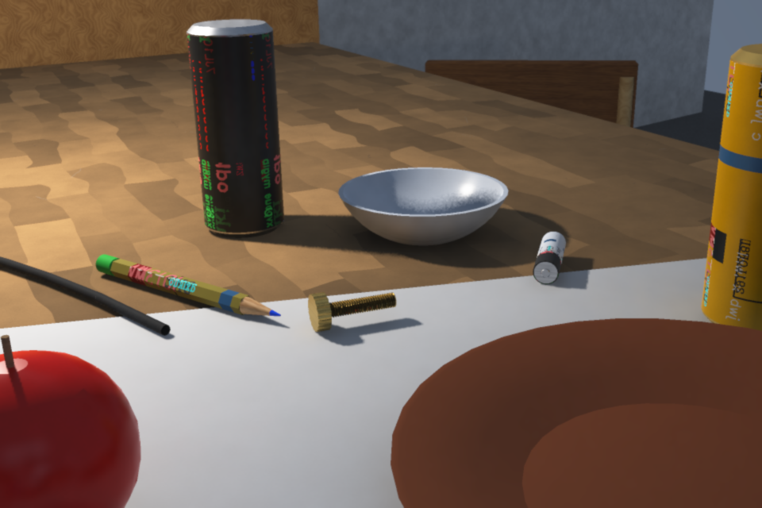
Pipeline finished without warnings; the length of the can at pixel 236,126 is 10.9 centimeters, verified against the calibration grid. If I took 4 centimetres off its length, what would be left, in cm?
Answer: It works out to 6.9 centimetres.
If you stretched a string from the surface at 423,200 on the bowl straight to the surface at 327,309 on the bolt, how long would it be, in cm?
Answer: 16.1 centimetres
